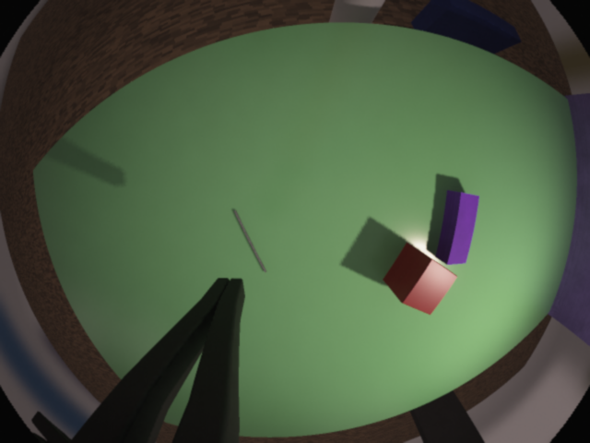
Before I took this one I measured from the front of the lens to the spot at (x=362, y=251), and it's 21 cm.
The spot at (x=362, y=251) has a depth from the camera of 21 cm.
